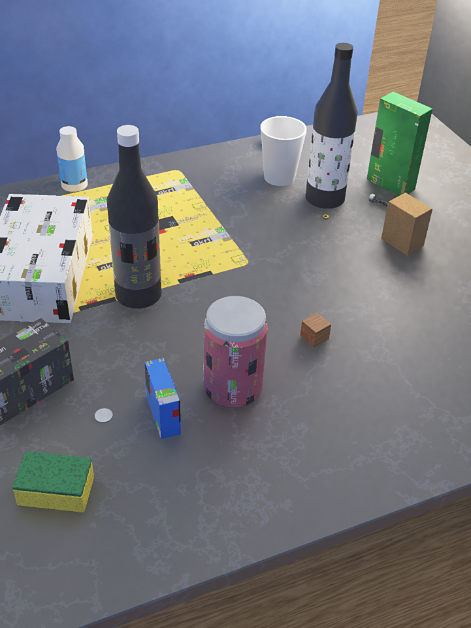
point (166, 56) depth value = 70.8 inches
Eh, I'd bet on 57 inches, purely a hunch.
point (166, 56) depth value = 70.8 inches
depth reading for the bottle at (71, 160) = 58.9 inches
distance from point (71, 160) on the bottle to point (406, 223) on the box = 24.4 inches
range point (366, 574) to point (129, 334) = 29.8 inches
